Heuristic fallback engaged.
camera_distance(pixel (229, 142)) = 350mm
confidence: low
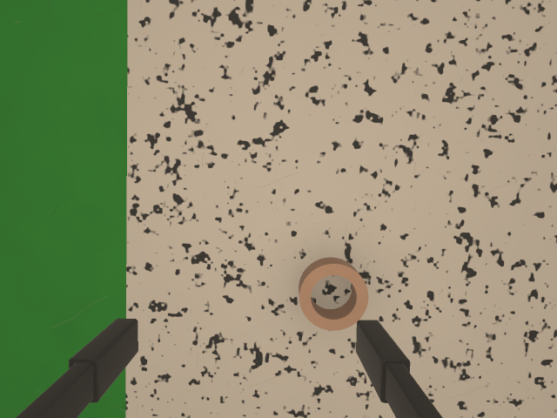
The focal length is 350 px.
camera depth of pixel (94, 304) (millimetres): 268
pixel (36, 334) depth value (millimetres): 272
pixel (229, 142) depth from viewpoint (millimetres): 253
